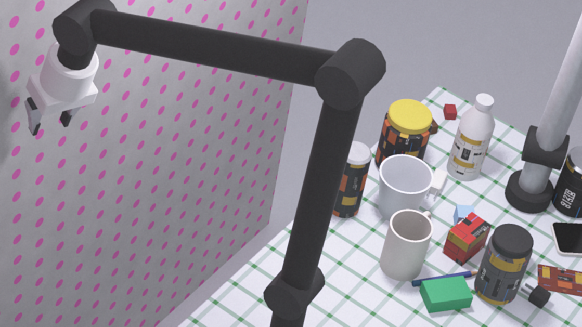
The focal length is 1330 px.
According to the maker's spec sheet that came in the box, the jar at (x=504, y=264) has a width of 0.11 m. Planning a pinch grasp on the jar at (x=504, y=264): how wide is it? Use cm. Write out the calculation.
Actual size = 11.0 cm (as stated)
So the width is 11.0 cm.
